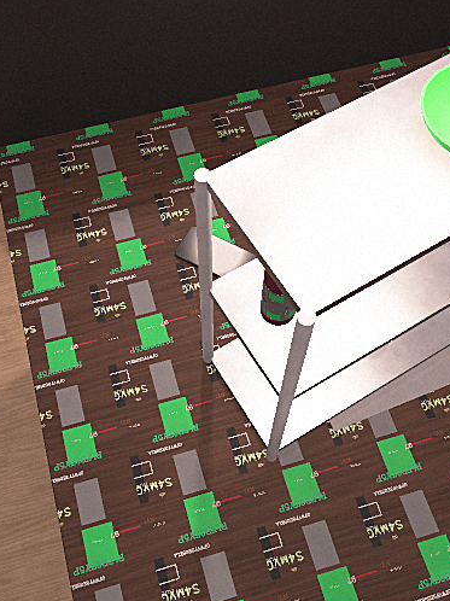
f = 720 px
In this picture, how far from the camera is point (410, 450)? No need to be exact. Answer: Around 115 cm.
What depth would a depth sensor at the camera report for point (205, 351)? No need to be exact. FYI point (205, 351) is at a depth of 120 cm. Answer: 120 cm.
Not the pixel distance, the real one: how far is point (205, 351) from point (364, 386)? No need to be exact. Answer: Around 27 cm.
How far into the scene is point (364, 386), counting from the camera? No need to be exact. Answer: Around 121 cm.
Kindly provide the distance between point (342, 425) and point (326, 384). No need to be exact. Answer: Around 7 cm.
